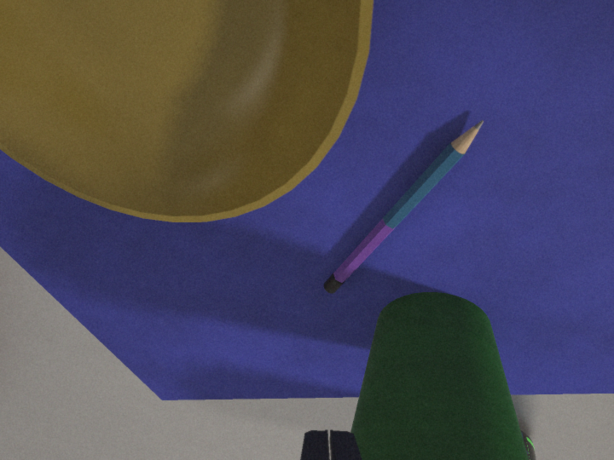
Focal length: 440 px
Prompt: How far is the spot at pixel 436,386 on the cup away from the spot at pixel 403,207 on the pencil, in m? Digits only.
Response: 0.071

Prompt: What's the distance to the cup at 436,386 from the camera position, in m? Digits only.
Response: 0.171

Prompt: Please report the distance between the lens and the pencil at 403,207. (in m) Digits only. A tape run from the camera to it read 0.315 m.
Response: 0.315

